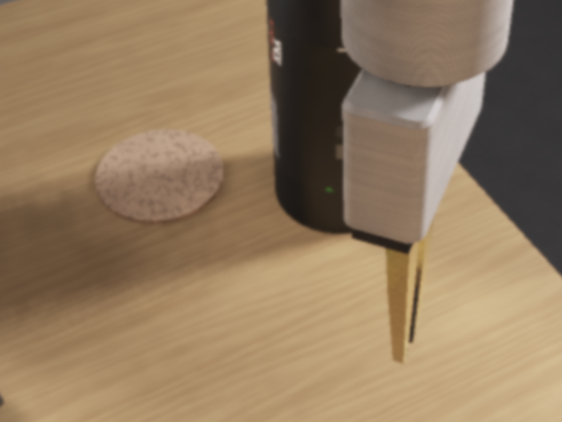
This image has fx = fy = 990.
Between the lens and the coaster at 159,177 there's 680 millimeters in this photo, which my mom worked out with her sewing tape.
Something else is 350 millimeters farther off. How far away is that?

Going by the figure you gave, it's 1030 millimeters.

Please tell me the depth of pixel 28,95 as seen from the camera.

The depth is 747 millimeters.

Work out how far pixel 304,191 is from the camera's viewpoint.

Depth: 626 millimeters.

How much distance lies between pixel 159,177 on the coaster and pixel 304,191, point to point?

112 millimeters

